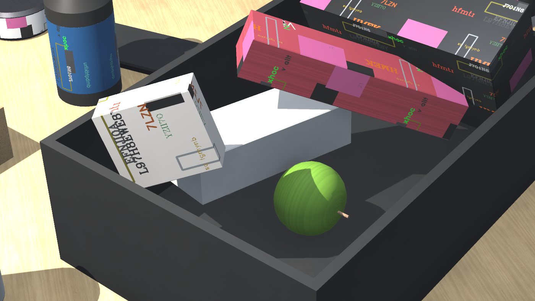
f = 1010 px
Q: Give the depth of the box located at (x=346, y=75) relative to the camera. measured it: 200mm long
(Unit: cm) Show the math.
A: Actual size = 20.0 cm (your figure)
Edge pixels: (238, 41), (464, 113)
Size in pixels = √((464 - 238)² + (113 - 41)²) = 237 px
Distance = focal length × actual size / size in pixels = 1010 × 20.0 / 237 = 85.2 cm
